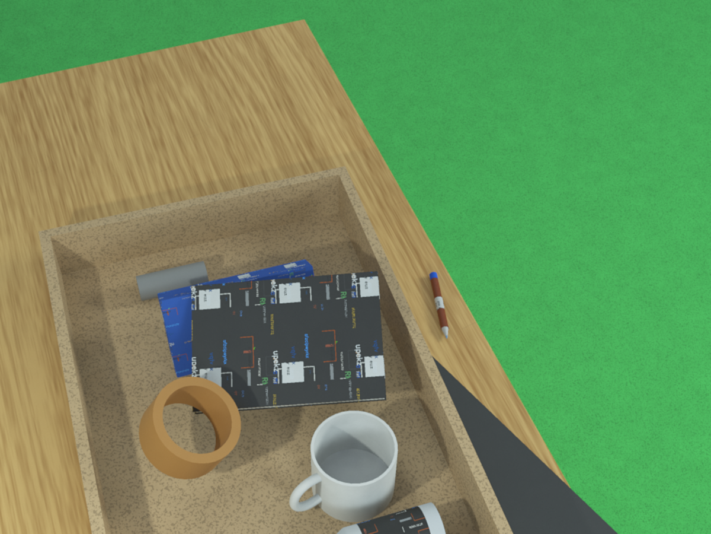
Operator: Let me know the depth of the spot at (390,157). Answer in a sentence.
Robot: I'd estimate 2.846 m.
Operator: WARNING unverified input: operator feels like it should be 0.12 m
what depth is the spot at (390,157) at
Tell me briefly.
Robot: Around 2.846 m.
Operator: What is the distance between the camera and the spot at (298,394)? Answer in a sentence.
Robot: It's about 1.165 m away.
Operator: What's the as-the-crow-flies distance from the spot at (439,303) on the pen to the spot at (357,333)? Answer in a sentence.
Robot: My estimate is 0.185 m.
